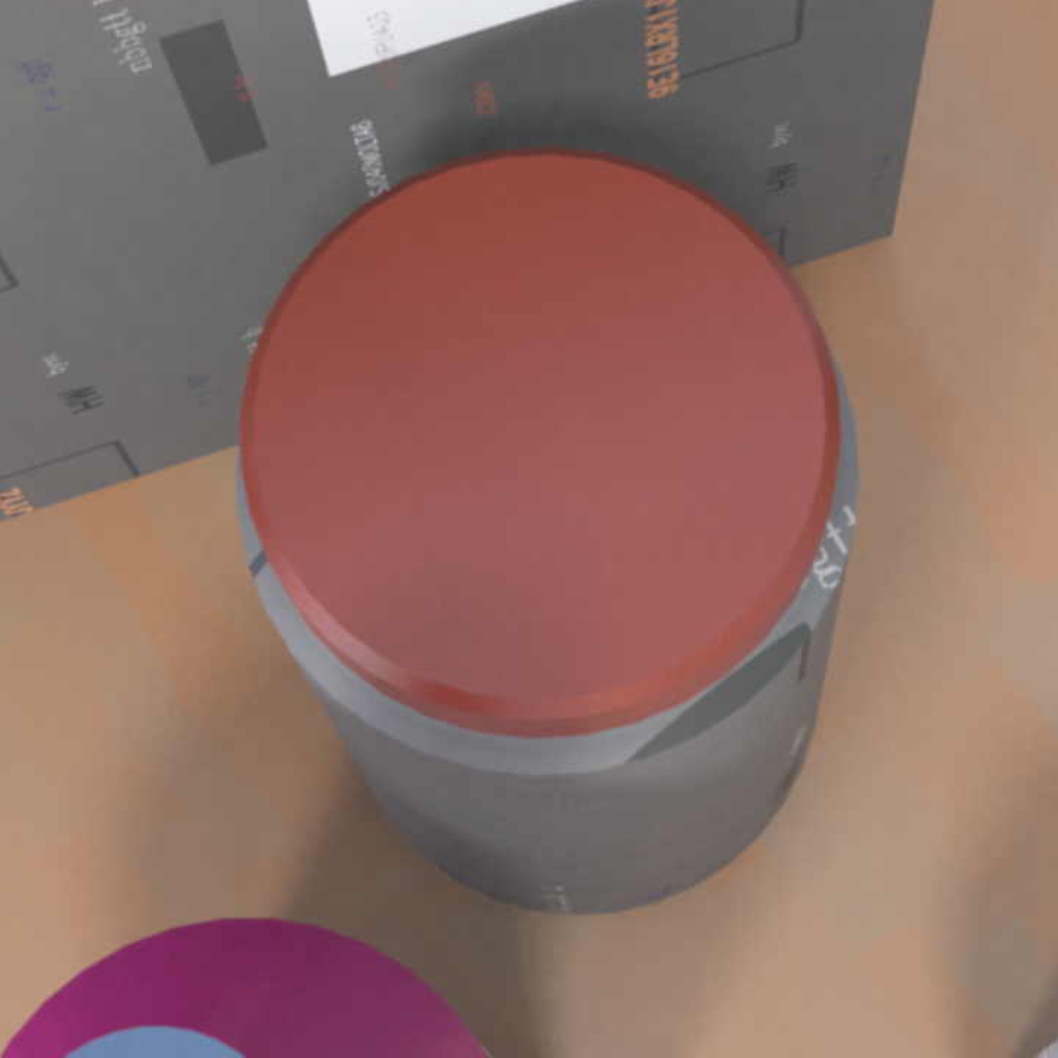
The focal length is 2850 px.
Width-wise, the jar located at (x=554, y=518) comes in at 3.1in.
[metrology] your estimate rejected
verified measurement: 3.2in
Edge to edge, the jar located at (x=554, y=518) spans 3.2in.
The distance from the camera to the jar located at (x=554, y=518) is 14.2in.
